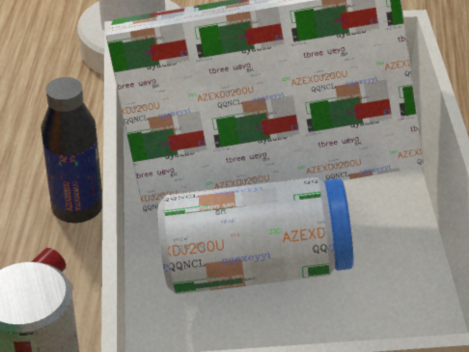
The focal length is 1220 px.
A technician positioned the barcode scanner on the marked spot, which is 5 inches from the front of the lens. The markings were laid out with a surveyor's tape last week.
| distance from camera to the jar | 37 inches |
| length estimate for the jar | 6 inches |
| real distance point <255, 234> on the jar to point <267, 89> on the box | 5 inches |
